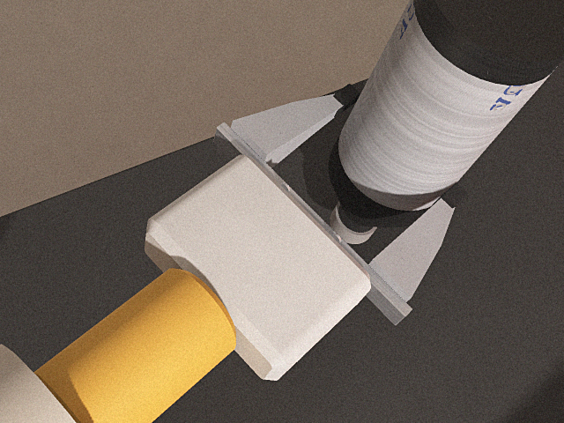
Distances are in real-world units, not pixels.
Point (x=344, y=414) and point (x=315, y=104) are 8.3 inches apart.
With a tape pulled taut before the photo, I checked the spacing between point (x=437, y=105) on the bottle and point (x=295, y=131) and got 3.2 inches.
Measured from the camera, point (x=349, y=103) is 15.7 inches away.
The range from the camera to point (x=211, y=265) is 12.5 inches.
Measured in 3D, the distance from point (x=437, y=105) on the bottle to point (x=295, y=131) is 3.2 inches.
